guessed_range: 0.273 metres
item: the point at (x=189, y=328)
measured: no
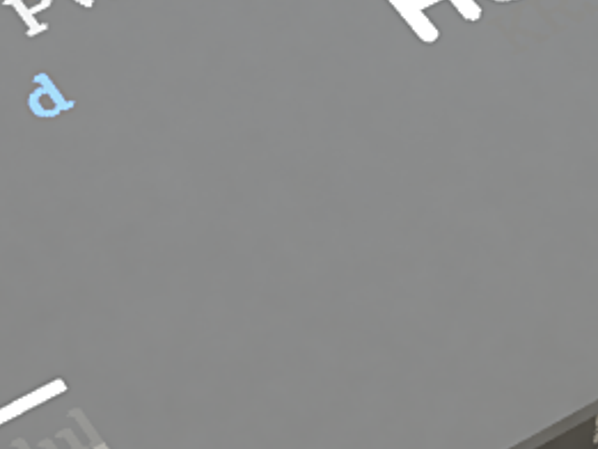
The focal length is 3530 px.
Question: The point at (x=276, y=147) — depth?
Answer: It's roughly 0.313 metres from the lens.

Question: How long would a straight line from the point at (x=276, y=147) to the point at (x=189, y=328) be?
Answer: Approximately 0.021 metres.

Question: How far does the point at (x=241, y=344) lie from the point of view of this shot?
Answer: I'd estimate 0.301 metres.

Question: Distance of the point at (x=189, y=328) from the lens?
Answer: I'd estimate 0.302 metres.

